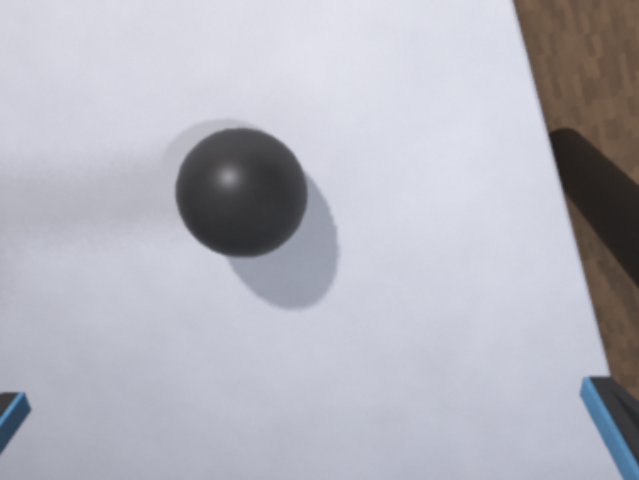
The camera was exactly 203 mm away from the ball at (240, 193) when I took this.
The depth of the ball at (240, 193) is 203 mm.
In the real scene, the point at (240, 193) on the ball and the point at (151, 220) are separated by 82 mm, point to point.
